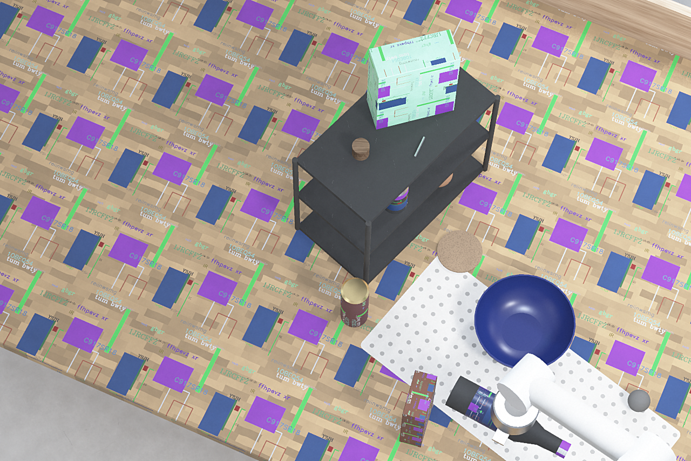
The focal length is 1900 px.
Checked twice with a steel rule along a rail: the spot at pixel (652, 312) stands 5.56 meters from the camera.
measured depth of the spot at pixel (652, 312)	5.56 meters
